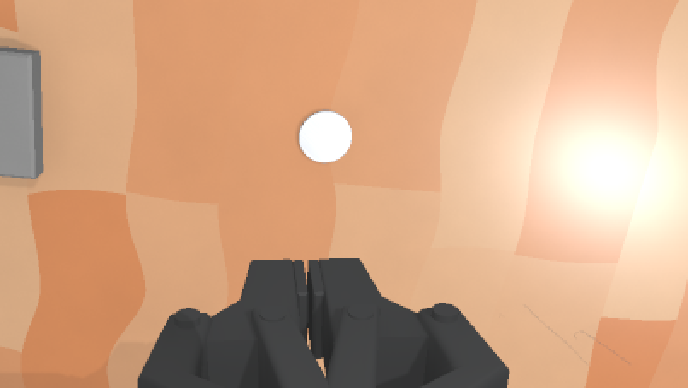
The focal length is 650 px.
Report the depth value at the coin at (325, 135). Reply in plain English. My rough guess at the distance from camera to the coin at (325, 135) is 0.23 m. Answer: Maybe 0.308 m.
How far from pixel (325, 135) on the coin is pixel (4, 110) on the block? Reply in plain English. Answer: Around 0.144 m, point to point.
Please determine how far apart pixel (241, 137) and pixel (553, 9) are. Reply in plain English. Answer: 0.153 m
